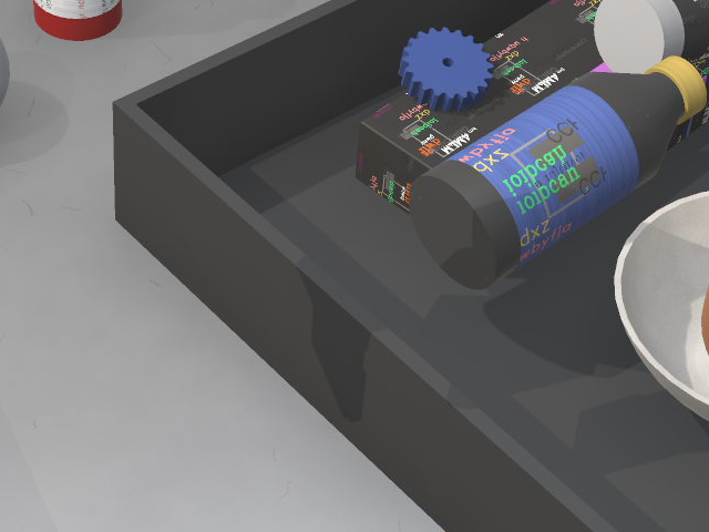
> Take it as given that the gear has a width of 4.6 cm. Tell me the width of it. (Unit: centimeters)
4.6 cm
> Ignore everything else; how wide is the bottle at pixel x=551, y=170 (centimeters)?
5.7 cm
